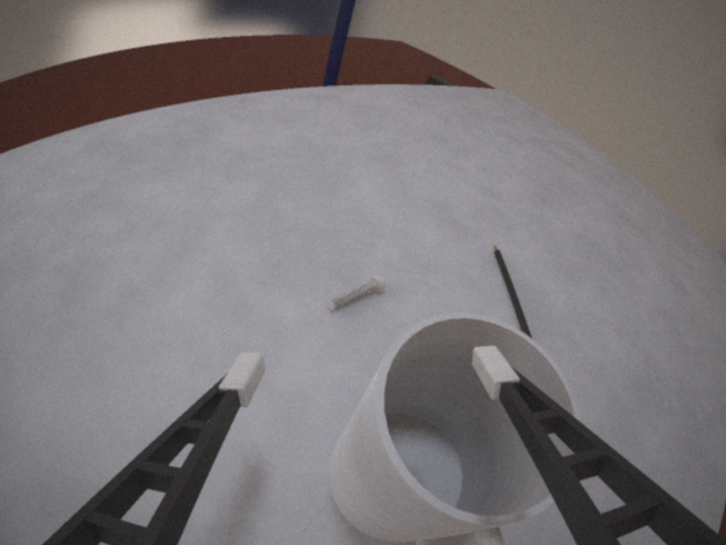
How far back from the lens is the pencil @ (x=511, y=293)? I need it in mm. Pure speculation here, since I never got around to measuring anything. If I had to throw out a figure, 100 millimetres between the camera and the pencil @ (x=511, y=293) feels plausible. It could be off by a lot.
Roughly 327 millimetres.

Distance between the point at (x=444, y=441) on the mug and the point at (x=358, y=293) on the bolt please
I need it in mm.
Roughly 127 millimetres.

